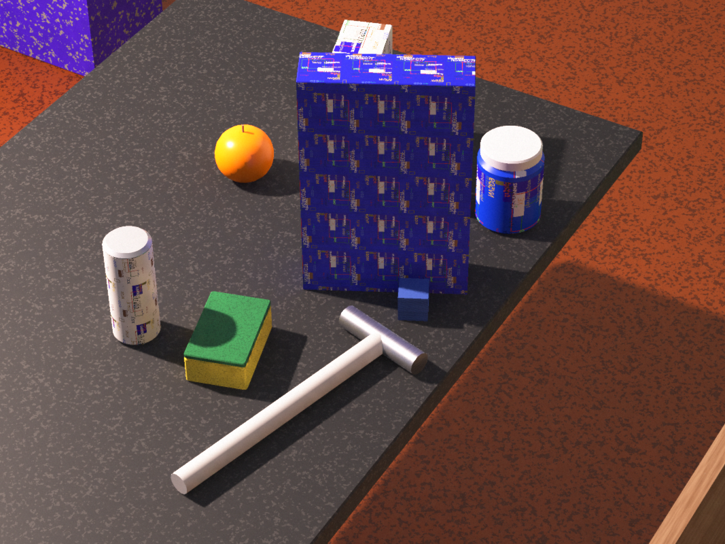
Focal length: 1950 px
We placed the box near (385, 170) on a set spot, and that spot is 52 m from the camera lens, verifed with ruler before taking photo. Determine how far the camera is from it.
52 m can't be right. It looks like about 2.1 m.
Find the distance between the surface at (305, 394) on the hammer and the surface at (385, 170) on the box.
0.26 m
